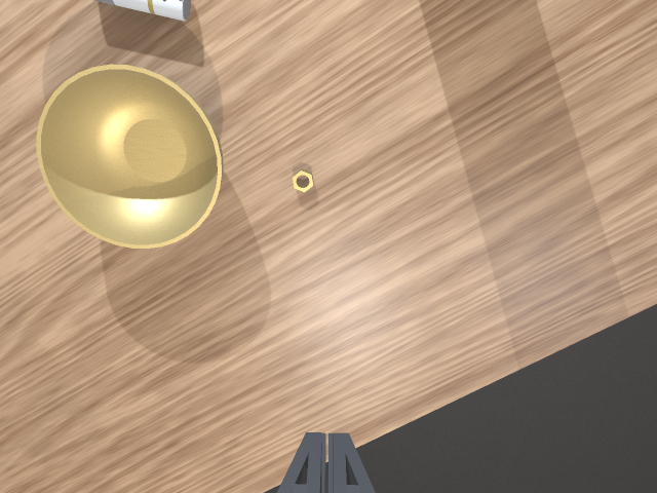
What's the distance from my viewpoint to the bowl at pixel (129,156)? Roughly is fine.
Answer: 15 inches
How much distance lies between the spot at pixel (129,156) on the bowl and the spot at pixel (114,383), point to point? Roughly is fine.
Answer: 9 inches
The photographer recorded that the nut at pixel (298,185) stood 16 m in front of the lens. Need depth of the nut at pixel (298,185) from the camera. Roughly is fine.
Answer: About 16 inches, going by the photo. Is 16 m a typo?
